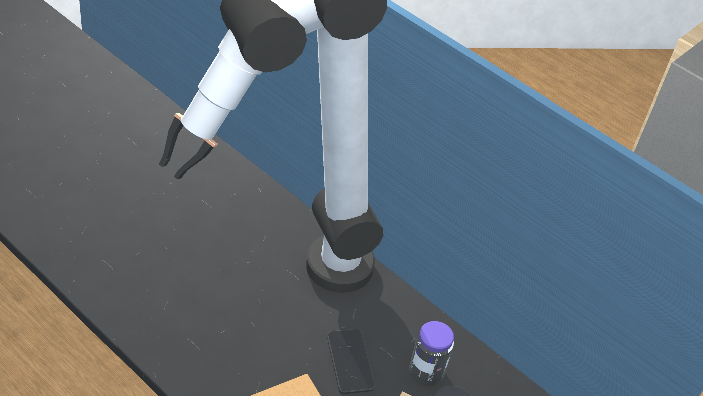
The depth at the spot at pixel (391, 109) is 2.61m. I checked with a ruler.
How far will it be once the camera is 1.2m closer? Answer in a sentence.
Going by the figure you gave, it's 1.41m.

